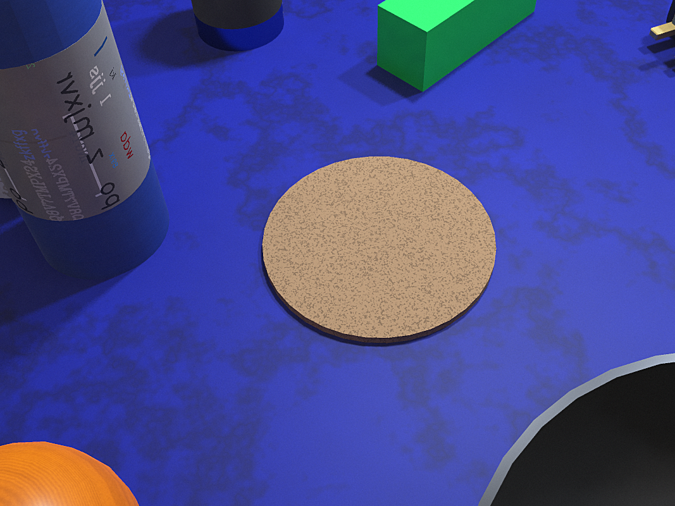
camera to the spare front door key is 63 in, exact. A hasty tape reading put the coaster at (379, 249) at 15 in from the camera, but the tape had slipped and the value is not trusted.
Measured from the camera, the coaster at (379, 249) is 13 in away.
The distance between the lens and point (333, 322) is 12 in.
